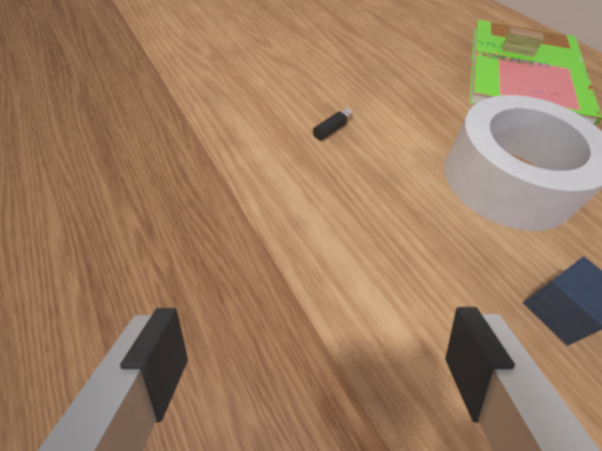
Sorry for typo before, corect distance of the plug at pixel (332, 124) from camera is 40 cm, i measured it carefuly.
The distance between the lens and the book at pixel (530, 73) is 47 cm.
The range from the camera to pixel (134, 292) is 112 cm.
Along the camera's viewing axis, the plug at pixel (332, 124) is 40 cm out.
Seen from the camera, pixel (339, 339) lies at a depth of 27 cm.
